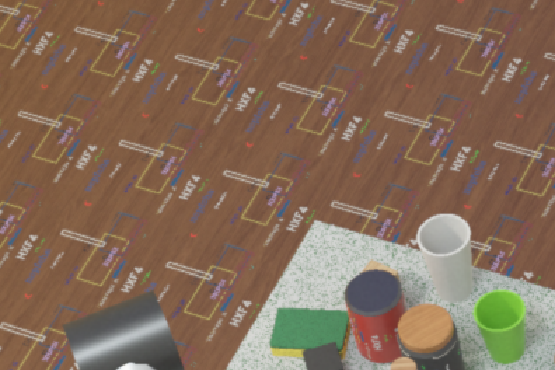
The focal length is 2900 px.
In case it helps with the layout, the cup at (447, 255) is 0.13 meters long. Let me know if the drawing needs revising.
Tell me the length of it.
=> 0.13 meters.
